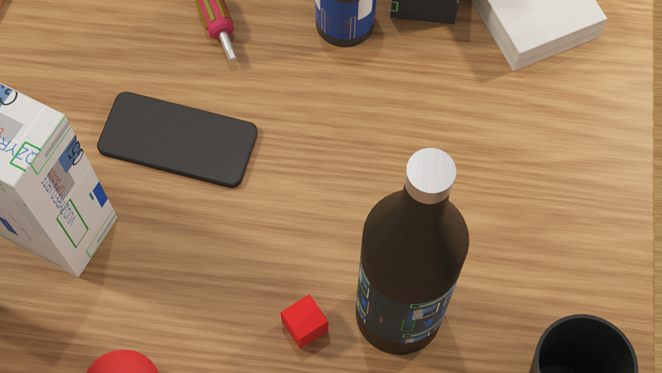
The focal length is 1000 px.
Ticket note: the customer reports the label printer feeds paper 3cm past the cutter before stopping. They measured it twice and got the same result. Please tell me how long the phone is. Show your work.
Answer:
Depth: about 94.2 cm
Edges: (106, 120), (249, 157)
Size in pixels = sqrt((249 - 106)^2 + (157 - 120)^2) = 148 px
True size = depth * size in pixels / focal length = 94.2 * 148 / 1000 = 13.9 cm
